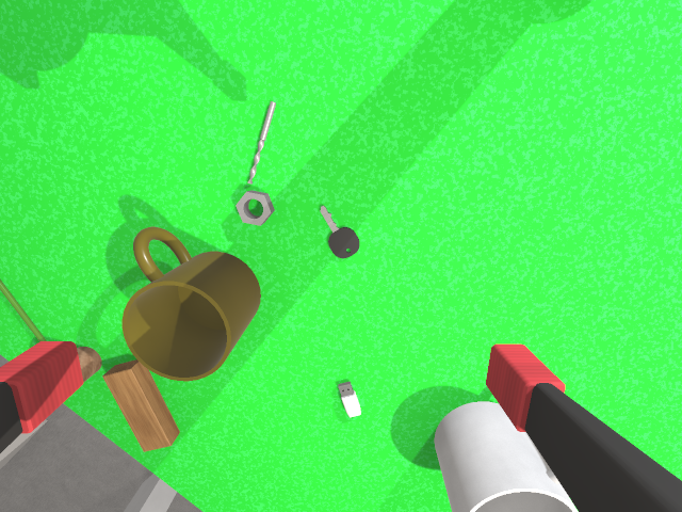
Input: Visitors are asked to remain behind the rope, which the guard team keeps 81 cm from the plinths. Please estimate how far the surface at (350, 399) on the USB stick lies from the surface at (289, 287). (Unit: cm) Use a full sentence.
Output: A string stretched from the surface at (350, 399) on the USB stick to the surface at (289, 287) would measure 12.4 cm.
